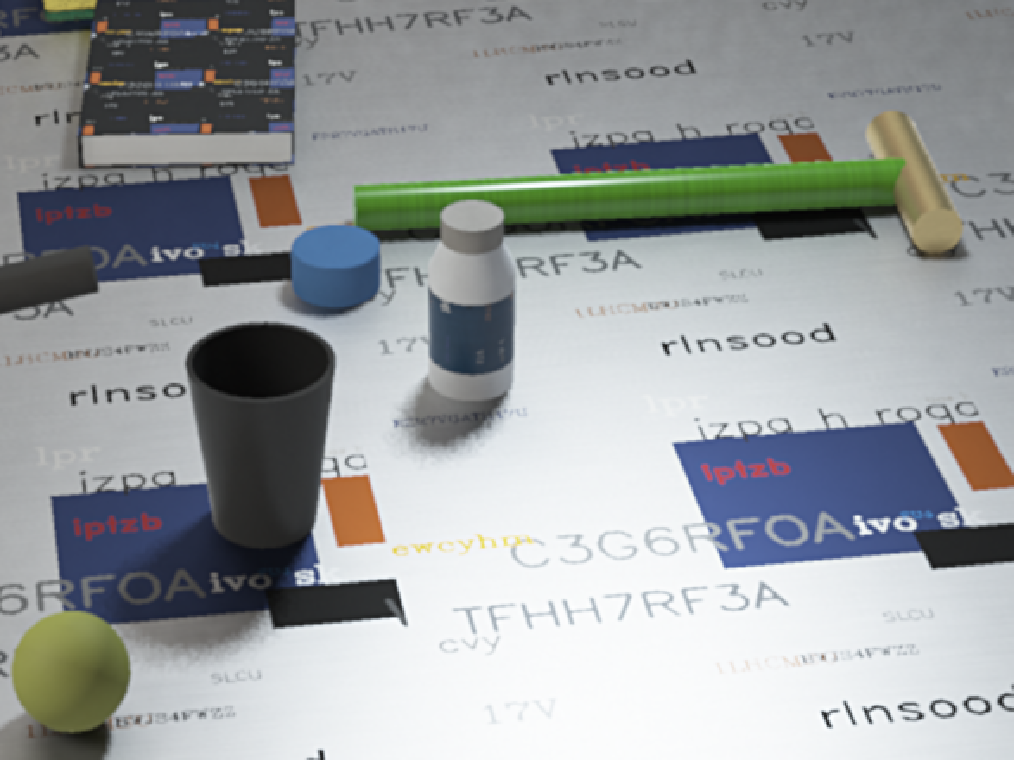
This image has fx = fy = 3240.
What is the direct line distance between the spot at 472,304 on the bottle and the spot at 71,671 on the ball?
0.3 meters
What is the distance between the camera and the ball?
1.3 meters
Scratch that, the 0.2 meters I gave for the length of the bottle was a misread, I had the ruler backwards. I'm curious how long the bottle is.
0.1 meters
